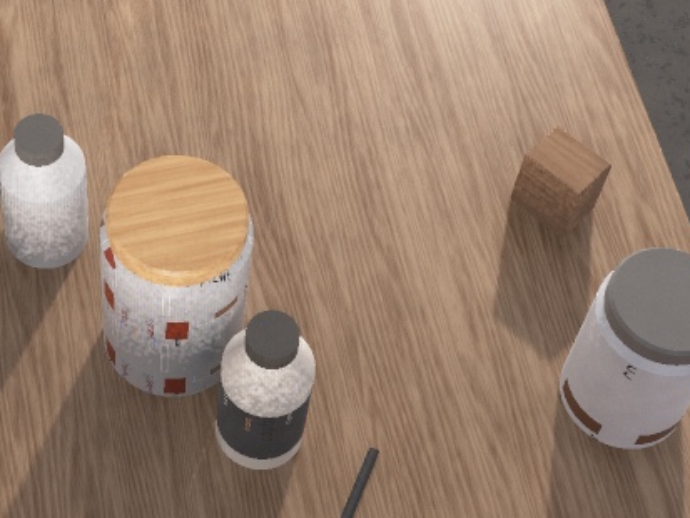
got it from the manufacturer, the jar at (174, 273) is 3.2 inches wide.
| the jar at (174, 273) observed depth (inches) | 34.7 |
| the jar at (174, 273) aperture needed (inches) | 3.2 |
